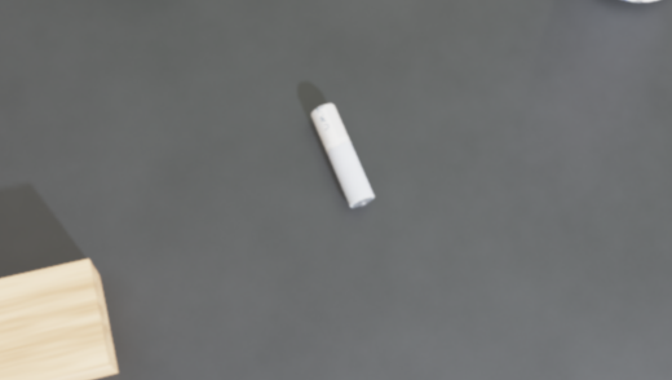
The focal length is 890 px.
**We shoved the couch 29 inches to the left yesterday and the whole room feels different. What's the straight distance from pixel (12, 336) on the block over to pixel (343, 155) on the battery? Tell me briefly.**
Approximately 6 inches.

